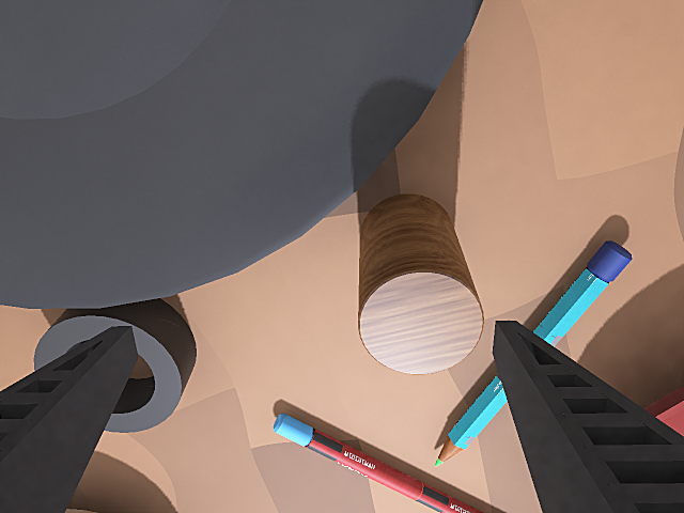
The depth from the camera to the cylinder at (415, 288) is 13.1 cm.
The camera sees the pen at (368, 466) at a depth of 21.9 cm.
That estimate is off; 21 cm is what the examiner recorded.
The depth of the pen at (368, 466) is 21 cm.
